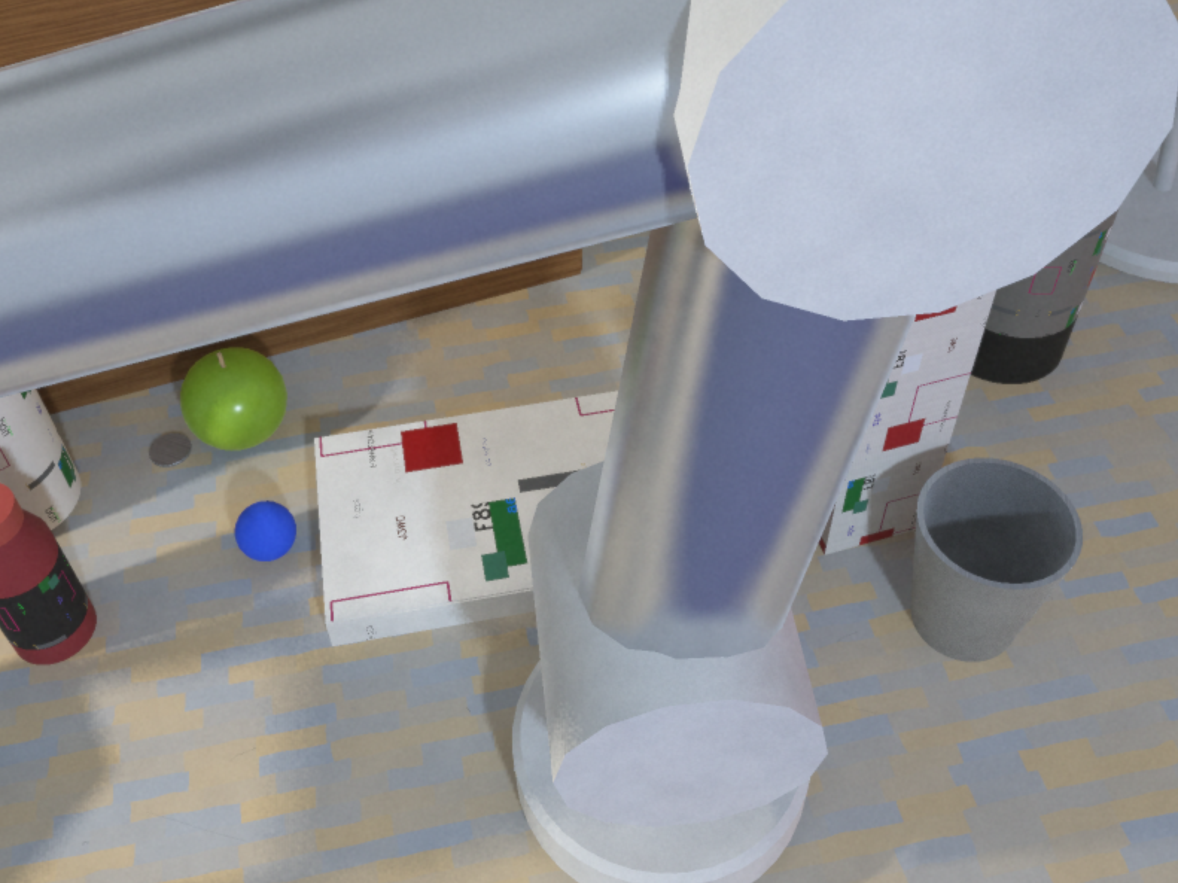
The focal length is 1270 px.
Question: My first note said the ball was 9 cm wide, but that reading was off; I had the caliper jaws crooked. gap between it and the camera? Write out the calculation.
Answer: Real size ≈ 3.1 cm
Edge pixels: (236, 530), (295, 530)
Apparent size = 295 - 236 = 59 px
Distance from the camera = focal length × real size / apparent size = 1270 × 3.1 / 59 = 66.7 cm
